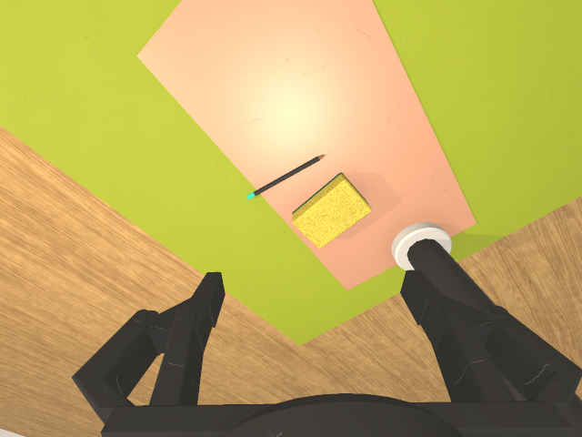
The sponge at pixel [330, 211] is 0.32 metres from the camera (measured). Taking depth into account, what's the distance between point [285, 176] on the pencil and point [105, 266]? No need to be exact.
~1.6 metres
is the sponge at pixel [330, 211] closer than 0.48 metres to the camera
Yes
